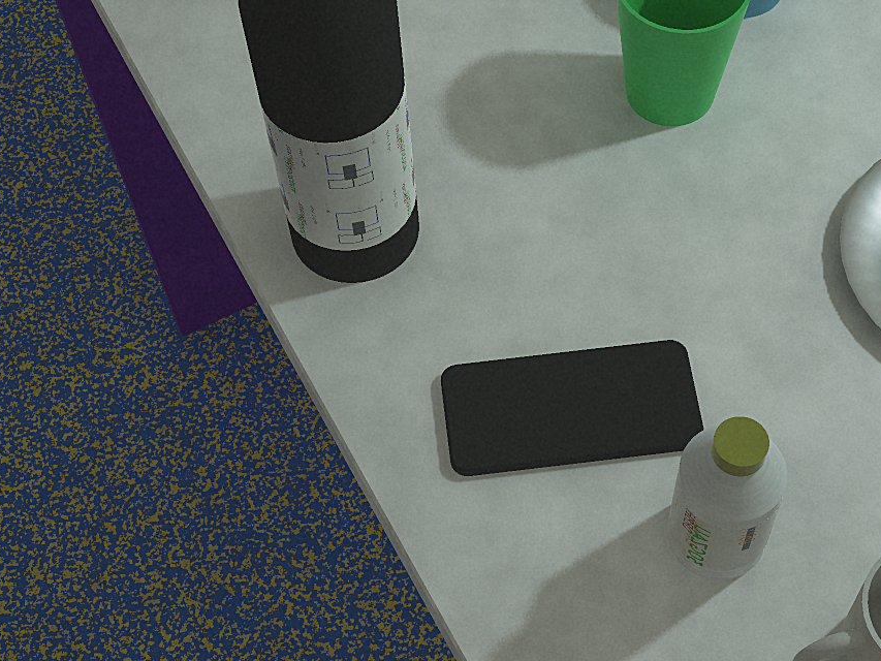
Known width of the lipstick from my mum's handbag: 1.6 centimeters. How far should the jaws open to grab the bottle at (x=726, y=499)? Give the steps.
Depth ≈ 87.7 cm
Endpoints: (676, 481), (775, 514)
Size in the image = √((775 − 676)² + (514 − 481)²) = 104 px
Focal length ≈ 1570 px
Real size = depth × size in the image / focal length = 87.7 × 104 / 1570 = 5.8 cm
